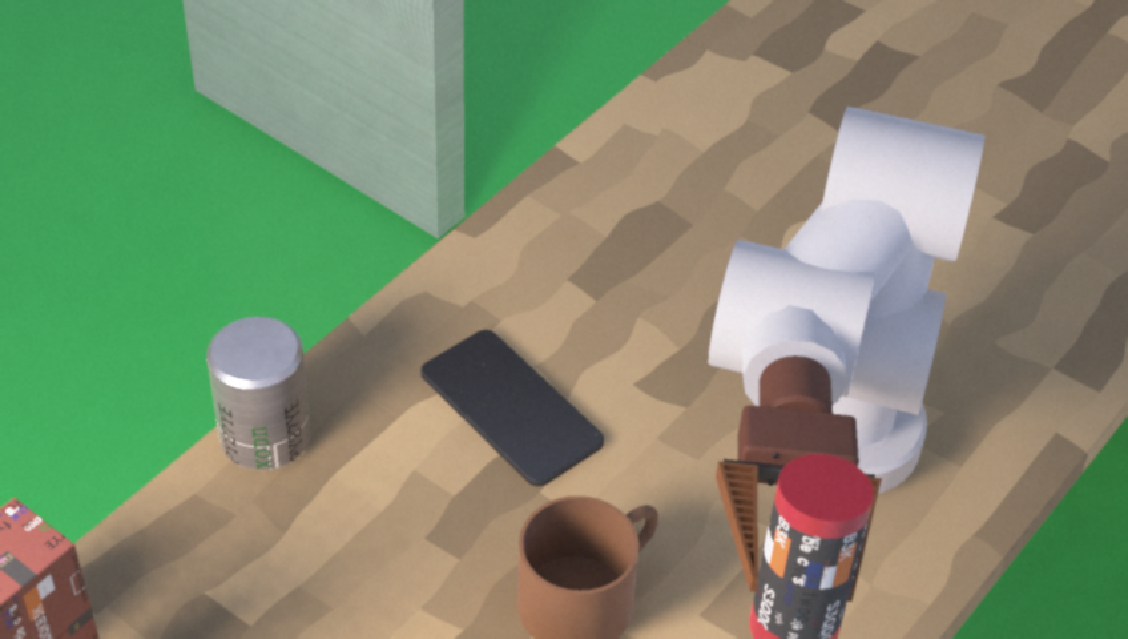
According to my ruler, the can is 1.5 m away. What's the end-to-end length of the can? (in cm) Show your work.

Depth = 150.0 cm (your figure)
Opposite edges: (251, 317), (266, 469)
Apparent span = sqrt((266 - 251)^2 + (469 - 317)^2) = 153 px
Focal length ≈ 1950 px
Actual span = depth * apparent span / focal length = 150.0 * 153 / 1950 = 11.8 cm
